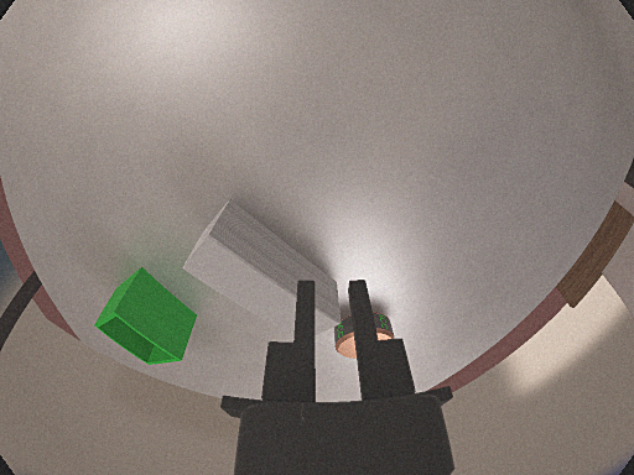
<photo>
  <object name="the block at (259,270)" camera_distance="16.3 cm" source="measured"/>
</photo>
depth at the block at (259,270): 16.3 cm
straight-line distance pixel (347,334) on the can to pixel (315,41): 28 cm
